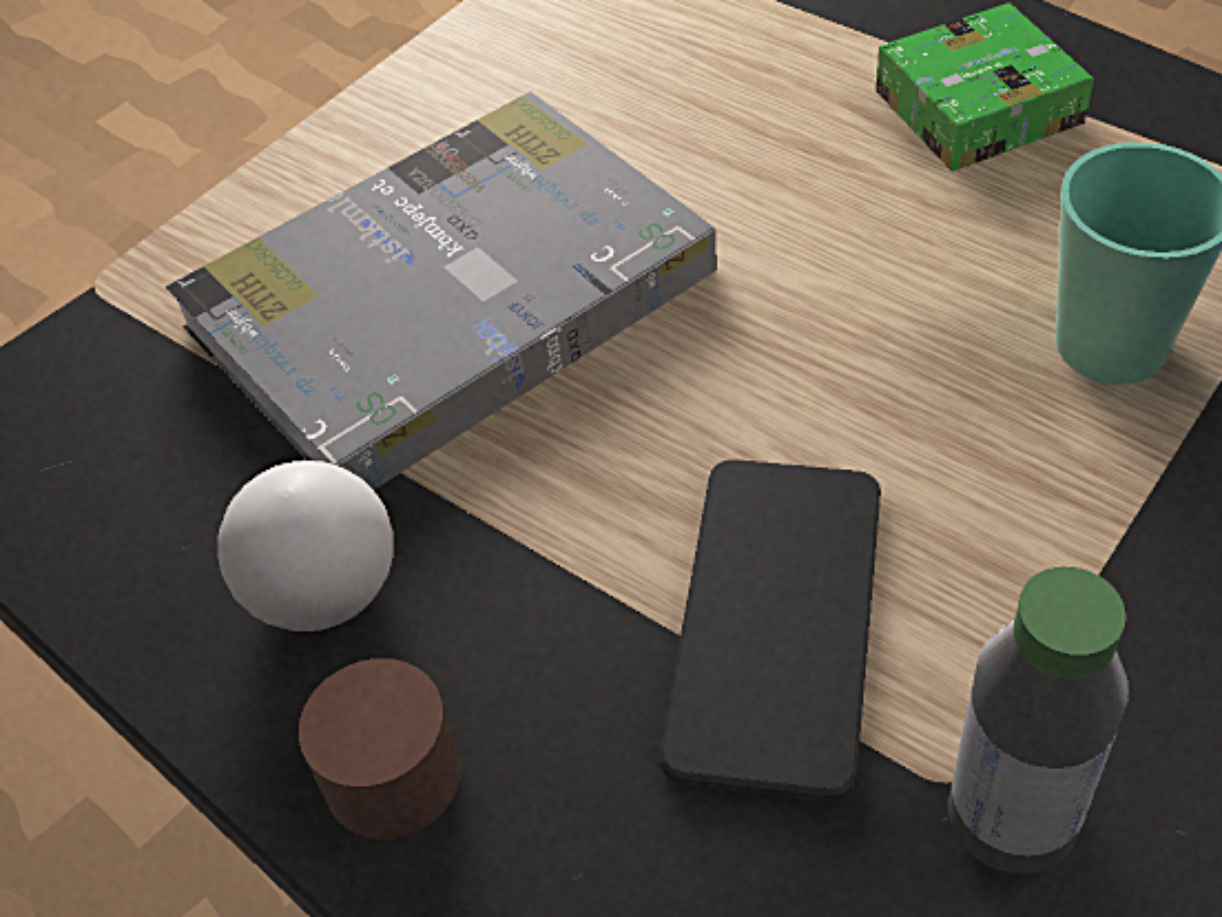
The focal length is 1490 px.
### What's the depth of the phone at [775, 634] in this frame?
56.4cm.

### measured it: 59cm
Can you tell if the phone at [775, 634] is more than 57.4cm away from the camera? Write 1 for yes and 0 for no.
1

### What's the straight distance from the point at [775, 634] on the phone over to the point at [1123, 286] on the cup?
20.7cm.

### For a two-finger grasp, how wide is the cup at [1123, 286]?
6.6cm.

